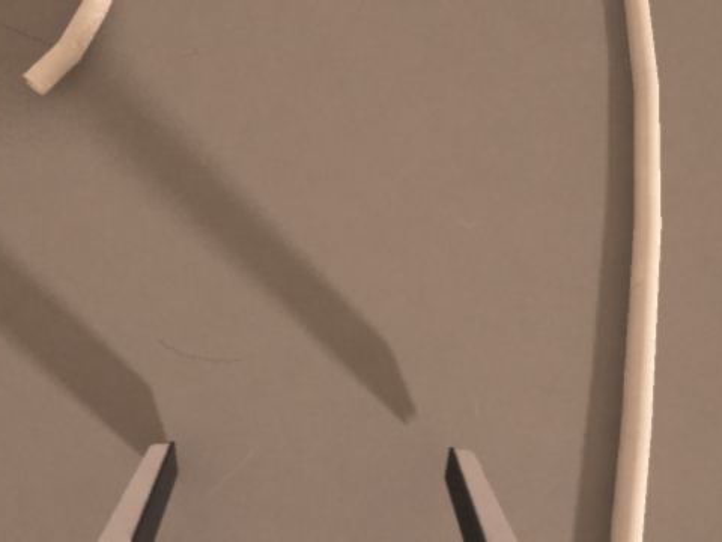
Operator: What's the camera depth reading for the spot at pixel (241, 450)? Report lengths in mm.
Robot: Roughly 102 mm.
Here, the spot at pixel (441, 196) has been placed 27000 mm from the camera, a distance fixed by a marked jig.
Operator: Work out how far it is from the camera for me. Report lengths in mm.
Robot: That 27000 mm doesn't fit this picture. I'd estimate 126 mm.
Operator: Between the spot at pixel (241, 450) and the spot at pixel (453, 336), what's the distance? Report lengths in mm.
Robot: ~55 mm
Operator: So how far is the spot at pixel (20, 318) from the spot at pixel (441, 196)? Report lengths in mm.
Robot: approx 104 mm
